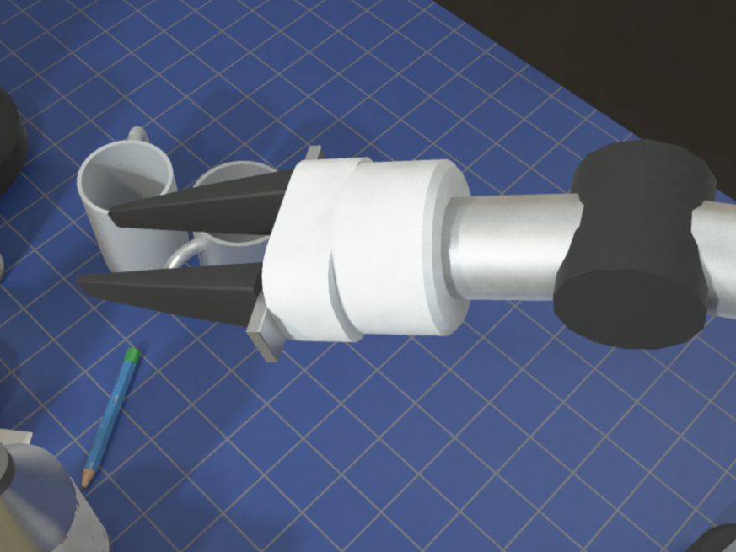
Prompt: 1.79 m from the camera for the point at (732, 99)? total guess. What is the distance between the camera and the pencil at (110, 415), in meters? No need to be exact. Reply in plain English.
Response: Along the camera's viewing axis, the pencil at (110, 415) is 0.67 m out.

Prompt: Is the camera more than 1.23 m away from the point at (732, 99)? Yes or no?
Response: Yes.

